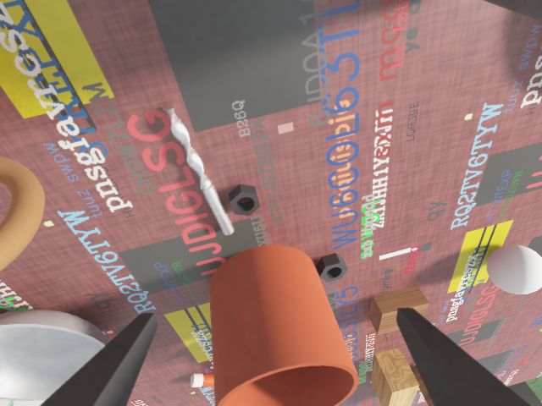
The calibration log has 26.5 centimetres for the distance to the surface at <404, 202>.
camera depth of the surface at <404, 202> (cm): 26.5
